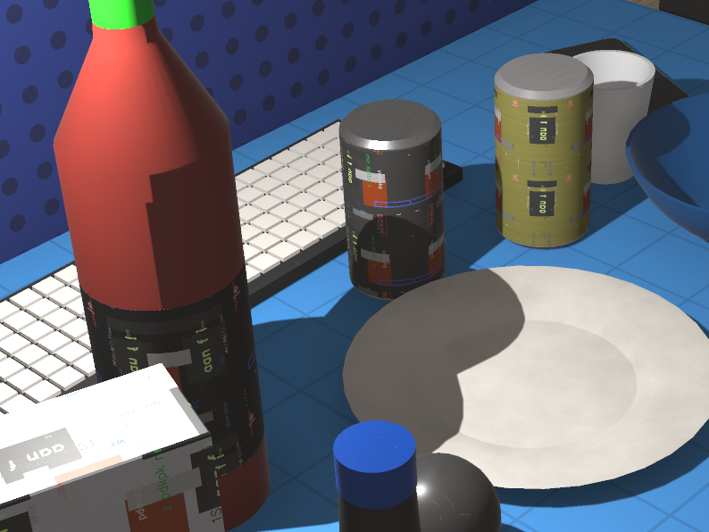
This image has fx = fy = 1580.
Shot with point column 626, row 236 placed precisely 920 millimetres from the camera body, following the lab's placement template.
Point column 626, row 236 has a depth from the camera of 920 millimetres.
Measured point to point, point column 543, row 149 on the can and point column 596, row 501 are 226 millimetres apart.
